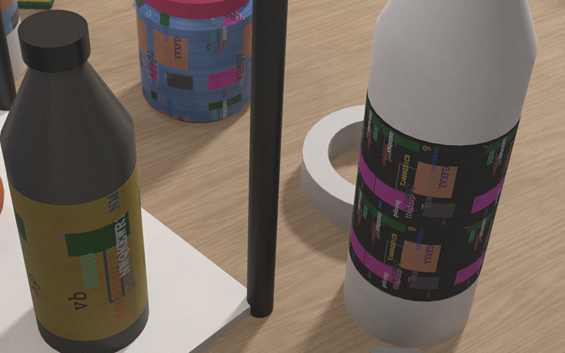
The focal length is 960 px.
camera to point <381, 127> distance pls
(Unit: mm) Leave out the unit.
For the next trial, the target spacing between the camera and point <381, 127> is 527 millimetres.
463
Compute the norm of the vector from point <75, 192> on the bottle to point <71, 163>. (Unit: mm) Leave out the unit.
16
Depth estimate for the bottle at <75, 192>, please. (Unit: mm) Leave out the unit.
442
